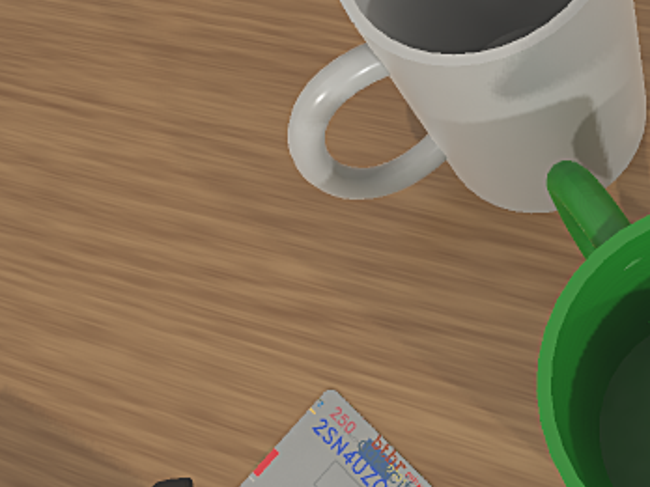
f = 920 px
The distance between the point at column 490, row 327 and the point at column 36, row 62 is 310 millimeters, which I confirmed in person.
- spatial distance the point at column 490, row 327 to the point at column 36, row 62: 310 millimeters
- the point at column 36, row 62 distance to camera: 554 millimeters
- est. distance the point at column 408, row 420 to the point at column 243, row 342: 92 millimeters
